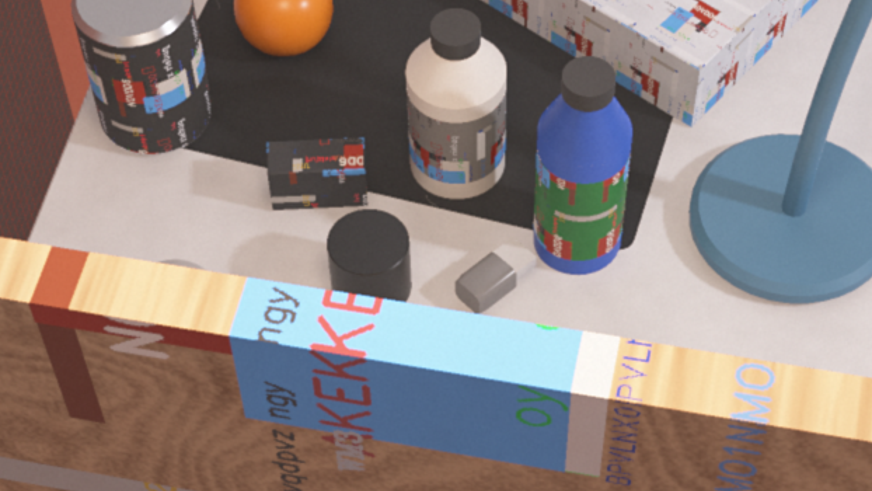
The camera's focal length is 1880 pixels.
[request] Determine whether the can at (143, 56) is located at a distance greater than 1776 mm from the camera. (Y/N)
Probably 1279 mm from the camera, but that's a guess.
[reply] N
